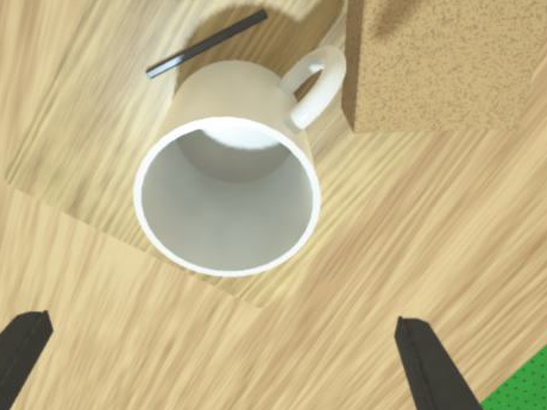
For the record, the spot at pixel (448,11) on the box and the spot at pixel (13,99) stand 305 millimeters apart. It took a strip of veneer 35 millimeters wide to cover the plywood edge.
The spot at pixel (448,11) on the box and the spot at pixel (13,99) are 305 millimeters apart.
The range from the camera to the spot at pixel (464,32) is 260 millimeters.
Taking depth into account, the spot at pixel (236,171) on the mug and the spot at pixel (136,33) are 125 millimeters apart.
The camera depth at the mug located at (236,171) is 357 millimeters.
